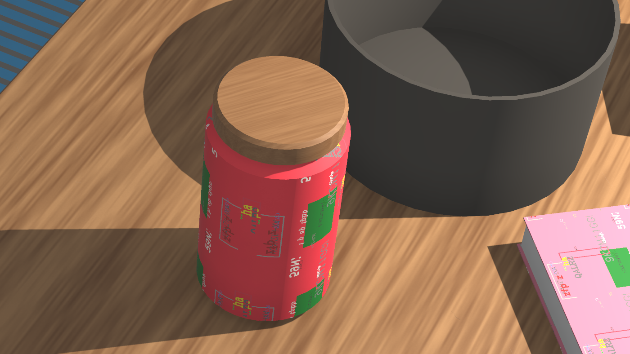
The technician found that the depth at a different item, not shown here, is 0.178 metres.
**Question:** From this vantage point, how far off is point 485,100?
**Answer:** 0.99 metres

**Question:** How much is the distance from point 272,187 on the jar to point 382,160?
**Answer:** 0.15 metres

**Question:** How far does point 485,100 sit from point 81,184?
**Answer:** 0.238 metres

